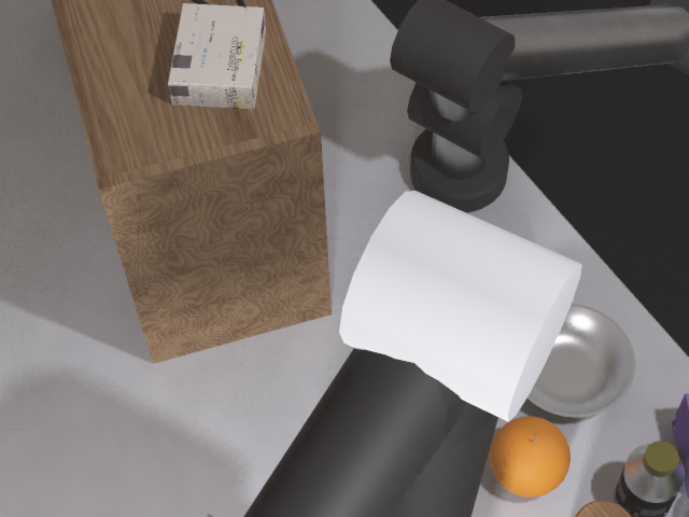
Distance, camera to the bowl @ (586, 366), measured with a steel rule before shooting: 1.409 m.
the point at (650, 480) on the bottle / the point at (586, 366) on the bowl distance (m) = 0.184
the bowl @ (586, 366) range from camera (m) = 1.409
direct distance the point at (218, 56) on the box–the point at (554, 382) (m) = 0.492
